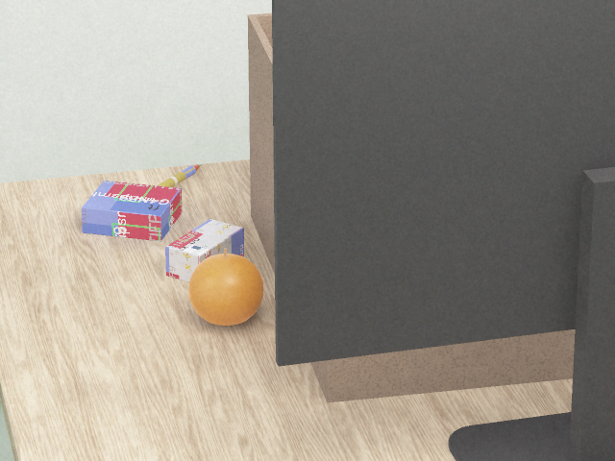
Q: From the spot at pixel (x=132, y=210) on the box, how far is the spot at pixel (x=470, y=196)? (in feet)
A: I'd say 2.1 feet.
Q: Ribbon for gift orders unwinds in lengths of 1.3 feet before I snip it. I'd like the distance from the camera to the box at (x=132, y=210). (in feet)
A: Estimated at 7.9 feet.
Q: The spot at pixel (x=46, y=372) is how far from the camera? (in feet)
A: The camera is 7.1 feet from the spot at pixel (x=46, y=372).
